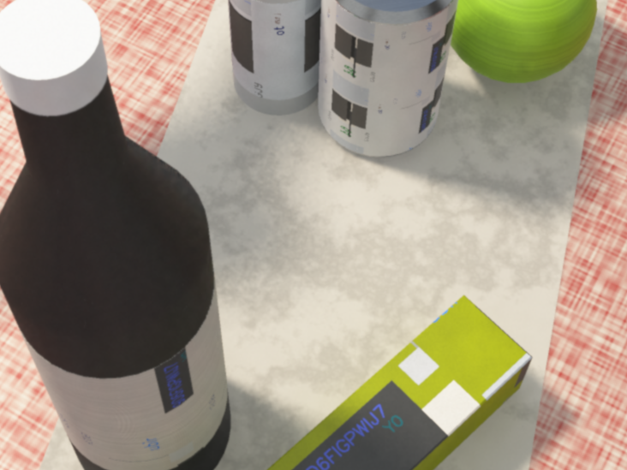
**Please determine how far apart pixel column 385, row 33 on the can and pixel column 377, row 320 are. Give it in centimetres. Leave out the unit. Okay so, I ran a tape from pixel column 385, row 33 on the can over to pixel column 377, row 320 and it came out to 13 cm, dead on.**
13

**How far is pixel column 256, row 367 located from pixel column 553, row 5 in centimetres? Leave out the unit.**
21.3

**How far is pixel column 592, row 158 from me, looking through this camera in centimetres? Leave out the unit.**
60.1

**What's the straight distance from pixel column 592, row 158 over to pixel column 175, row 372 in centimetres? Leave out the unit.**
27.4

